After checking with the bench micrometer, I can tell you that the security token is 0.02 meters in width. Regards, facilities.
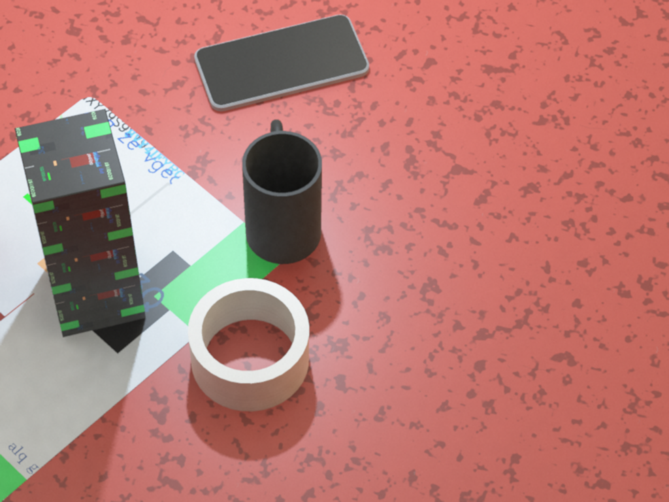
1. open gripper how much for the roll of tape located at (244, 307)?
~0.1 meters
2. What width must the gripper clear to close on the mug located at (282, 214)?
~0.06 meters
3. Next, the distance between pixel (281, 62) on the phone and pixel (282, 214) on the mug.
~0.23 meters
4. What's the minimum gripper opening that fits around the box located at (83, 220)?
~0.07 meters
